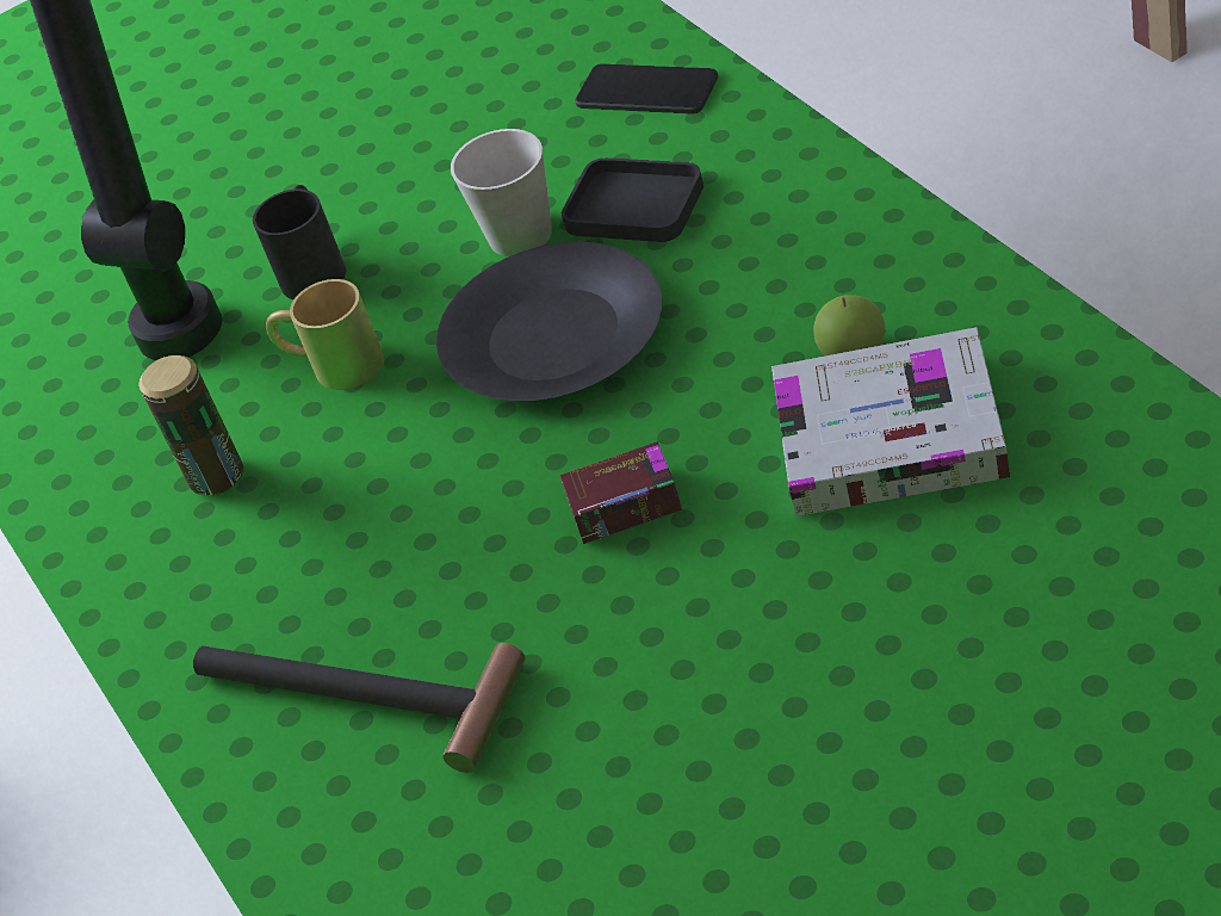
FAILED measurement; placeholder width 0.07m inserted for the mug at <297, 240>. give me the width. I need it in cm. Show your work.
Depth ≈ 217.8 cm
Edge pixels: (266, 254), (329, 228)
Apparent size = √((329 - 266)² + (254 - 228)²) = 68 px
Focal length ≈ 2250 px
Real size = depth · apparent size / focal length = 217.8 · 68 / 2250 = 6.6 cm
